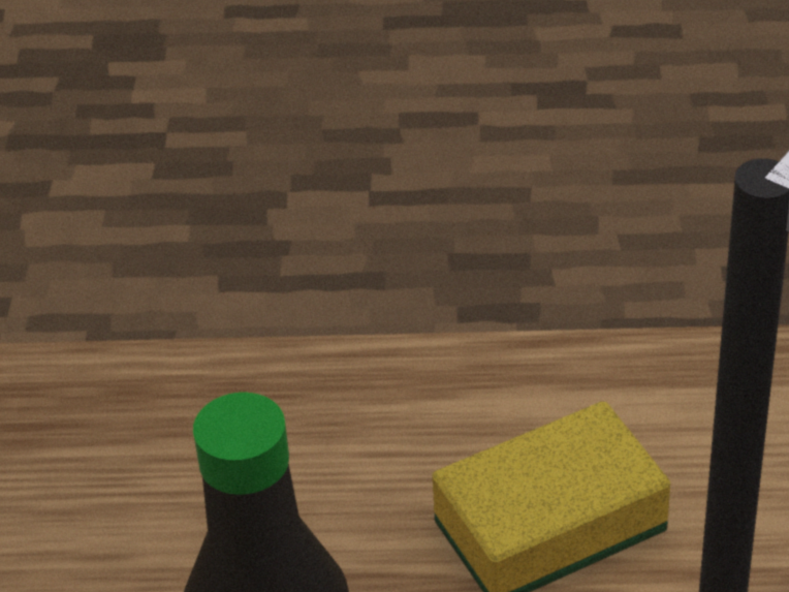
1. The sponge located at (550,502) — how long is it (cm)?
10 centimetres
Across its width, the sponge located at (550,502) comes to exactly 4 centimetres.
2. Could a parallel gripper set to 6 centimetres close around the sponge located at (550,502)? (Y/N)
Y
